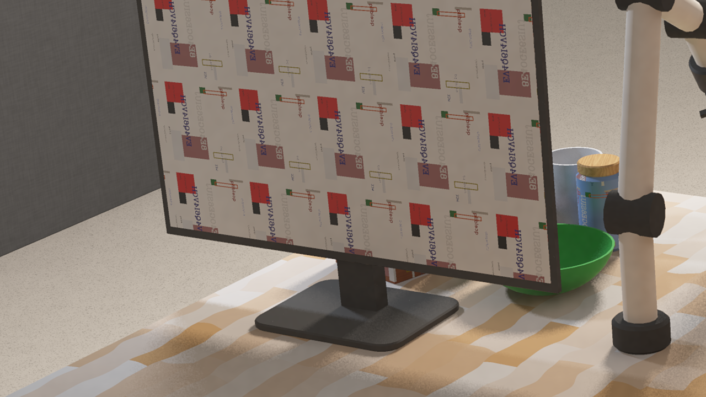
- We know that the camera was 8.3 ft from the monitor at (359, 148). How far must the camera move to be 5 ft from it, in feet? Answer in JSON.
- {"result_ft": 3.3}
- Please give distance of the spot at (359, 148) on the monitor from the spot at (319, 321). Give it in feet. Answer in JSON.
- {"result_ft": 0.8}
